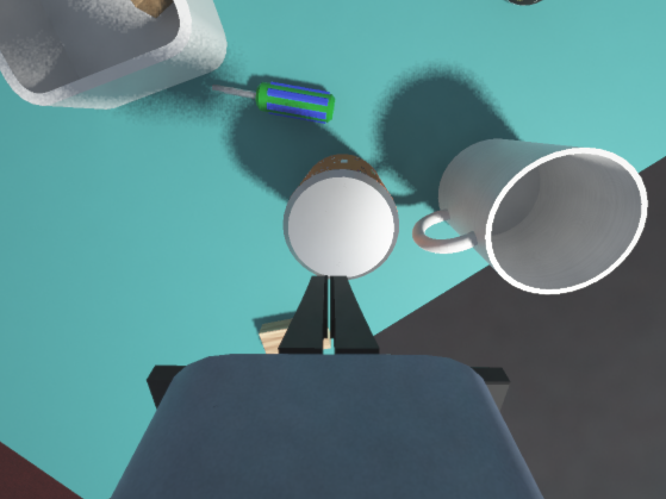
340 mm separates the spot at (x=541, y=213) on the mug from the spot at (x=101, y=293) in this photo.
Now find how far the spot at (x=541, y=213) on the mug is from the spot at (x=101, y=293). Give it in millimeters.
It comes to 340 mm.
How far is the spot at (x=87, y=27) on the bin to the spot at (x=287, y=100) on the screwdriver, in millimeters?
134 mm
